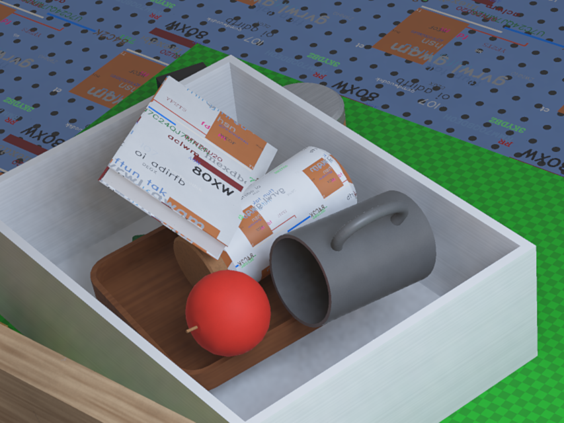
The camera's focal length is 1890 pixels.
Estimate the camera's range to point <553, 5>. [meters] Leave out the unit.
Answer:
3.4
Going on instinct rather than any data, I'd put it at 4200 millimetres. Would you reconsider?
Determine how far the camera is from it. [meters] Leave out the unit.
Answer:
3.4
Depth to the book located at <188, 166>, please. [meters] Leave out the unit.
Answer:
1.6
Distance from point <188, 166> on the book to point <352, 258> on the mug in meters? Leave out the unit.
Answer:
0.18
